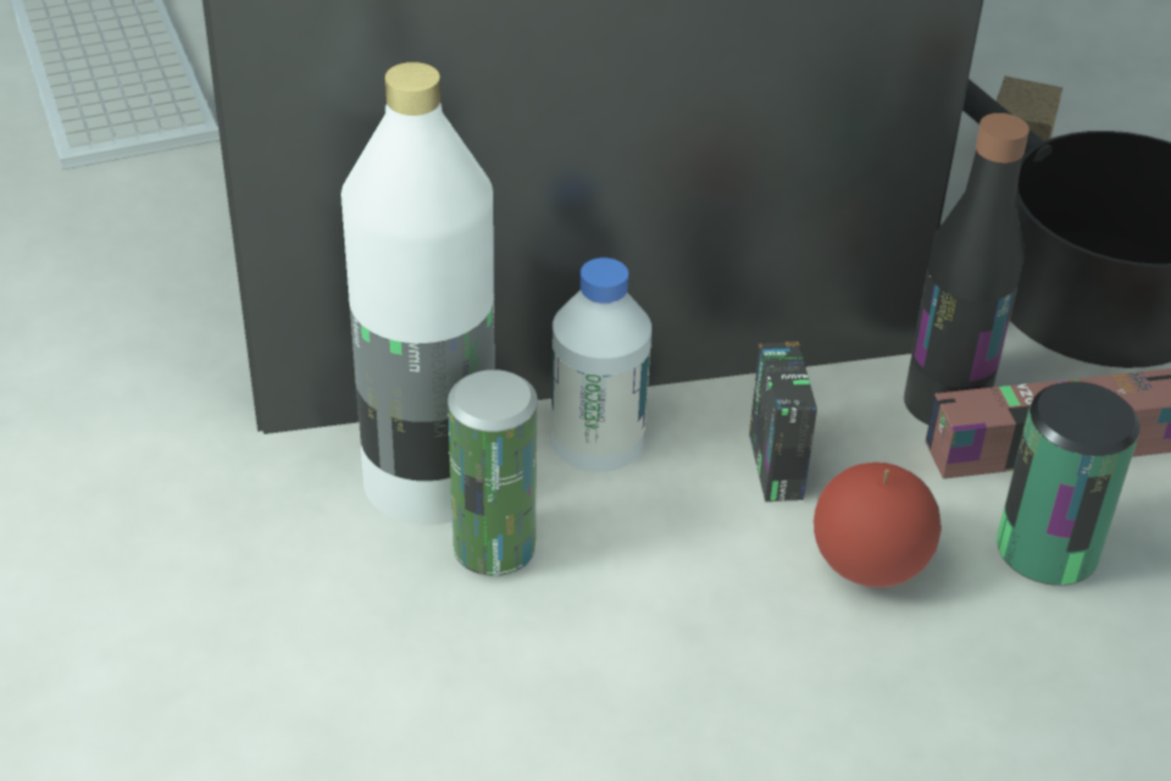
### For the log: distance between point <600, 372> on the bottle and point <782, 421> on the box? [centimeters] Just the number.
12

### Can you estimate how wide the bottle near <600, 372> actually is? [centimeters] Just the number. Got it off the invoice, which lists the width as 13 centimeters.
13

